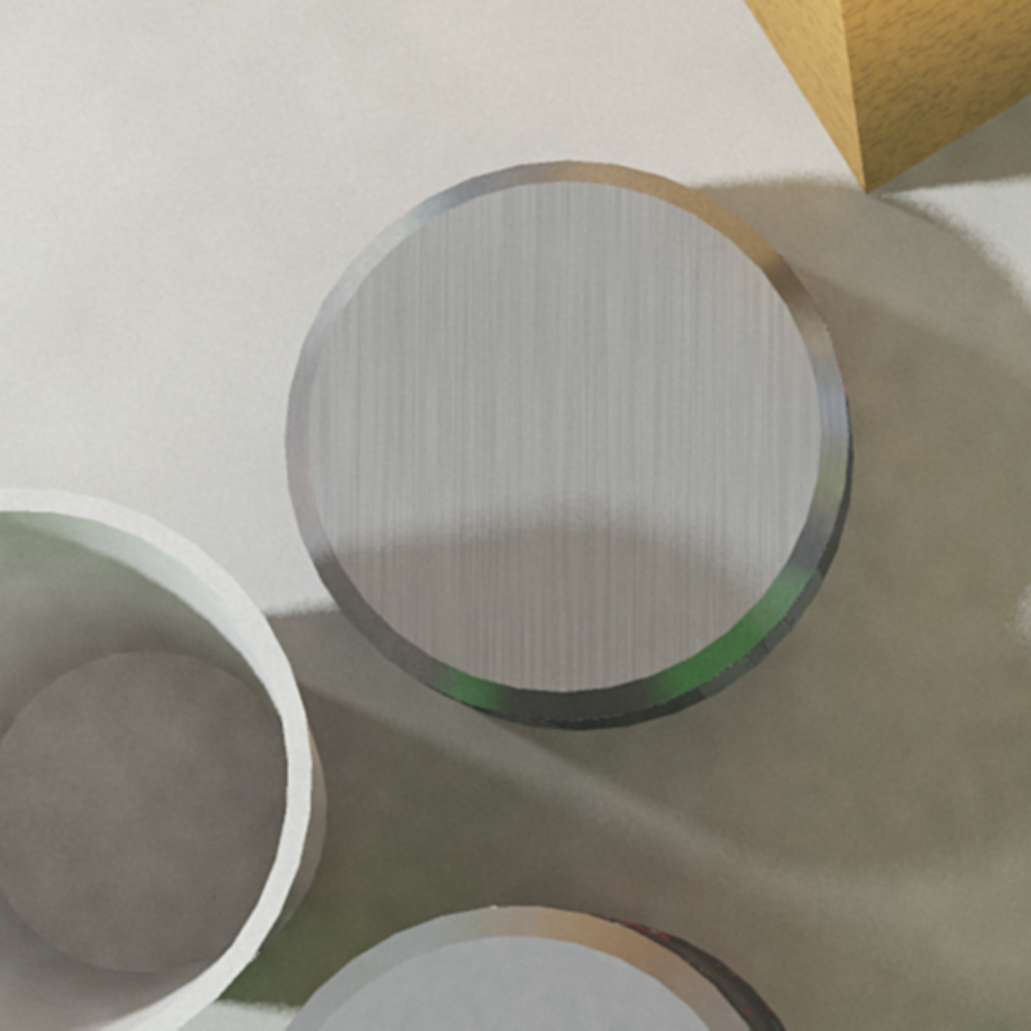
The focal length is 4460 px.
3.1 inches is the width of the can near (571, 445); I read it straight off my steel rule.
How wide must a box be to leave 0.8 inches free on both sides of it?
4.7 inches
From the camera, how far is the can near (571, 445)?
24 inches
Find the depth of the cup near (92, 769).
24.9 inches
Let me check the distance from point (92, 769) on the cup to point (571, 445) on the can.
3.4 inches
